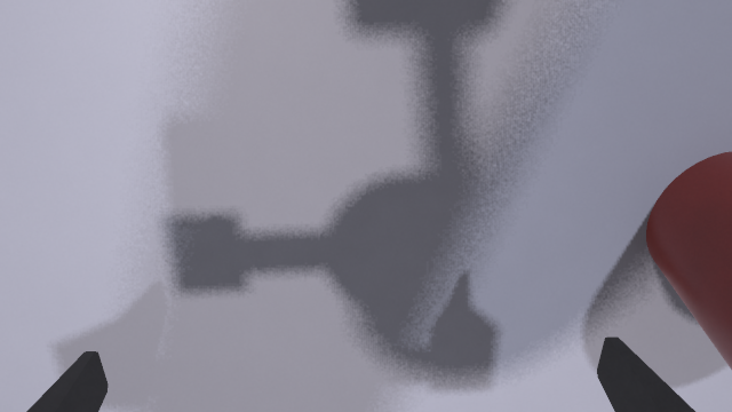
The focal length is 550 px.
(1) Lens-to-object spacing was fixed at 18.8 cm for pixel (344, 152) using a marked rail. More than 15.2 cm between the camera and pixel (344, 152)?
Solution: yep
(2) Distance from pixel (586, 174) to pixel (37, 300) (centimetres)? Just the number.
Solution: 20.9
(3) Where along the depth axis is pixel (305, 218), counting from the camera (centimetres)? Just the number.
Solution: 19.8
